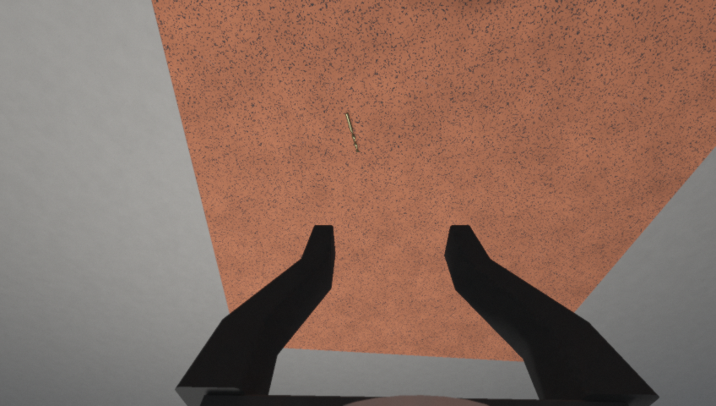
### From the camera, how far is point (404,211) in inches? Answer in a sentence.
Point (404,211) is at a depth of 19.2 inches.

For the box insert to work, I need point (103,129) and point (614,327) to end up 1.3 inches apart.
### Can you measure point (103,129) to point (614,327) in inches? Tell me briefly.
Straight-line distance, point (103,129) to point (614,327): 126.8 inches.

